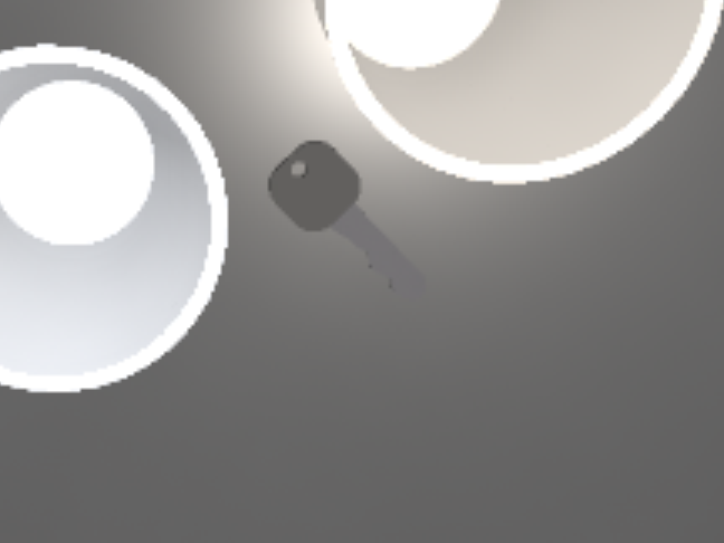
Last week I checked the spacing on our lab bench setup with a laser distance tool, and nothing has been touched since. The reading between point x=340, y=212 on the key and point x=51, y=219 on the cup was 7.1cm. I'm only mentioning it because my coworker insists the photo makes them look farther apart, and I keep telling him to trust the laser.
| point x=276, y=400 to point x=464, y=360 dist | 4.8cm. |
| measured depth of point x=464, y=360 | 36.9cm. |
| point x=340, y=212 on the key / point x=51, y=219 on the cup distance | 7.1cm. |
